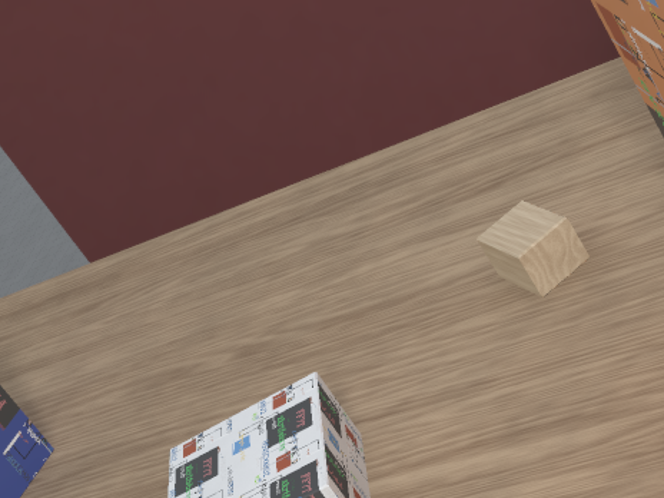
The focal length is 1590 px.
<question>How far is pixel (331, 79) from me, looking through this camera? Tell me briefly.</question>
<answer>Around 1366 millimetres.</answer>
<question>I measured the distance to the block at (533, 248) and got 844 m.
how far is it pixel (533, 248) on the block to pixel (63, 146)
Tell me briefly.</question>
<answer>Around 728 millimetres.</answer>
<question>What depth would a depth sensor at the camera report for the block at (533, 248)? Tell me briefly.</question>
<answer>That 844 m doesn't fit this picture. I'd estimate 844 millimetres.</answer>
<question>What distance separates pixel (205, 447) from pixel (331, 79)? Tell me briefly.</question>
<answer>Just about 603 millimetres.</answer>
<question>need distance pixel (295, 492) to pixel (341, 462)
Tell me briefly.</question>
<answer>~40 millimetres</answer>
